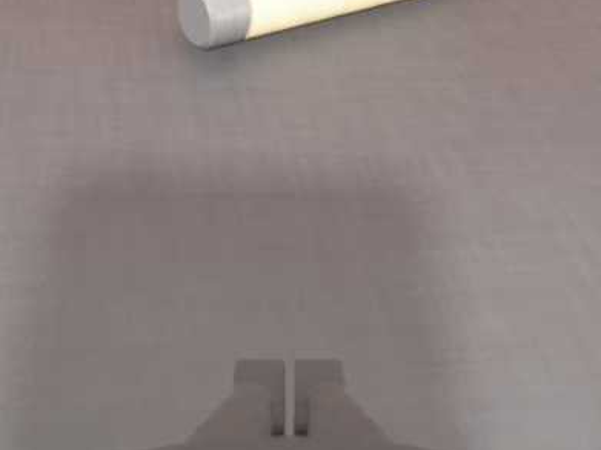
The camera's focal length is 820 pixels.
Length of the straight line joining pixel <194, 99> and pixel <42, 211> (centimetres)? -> 4.7cm
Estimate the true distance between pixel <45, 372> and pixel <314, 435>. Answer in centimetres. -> 5.8cm
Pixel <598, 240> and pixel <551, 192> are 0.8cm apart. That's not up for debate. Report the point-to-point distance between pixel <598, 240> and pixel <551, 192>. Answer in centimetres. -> 0.8cm
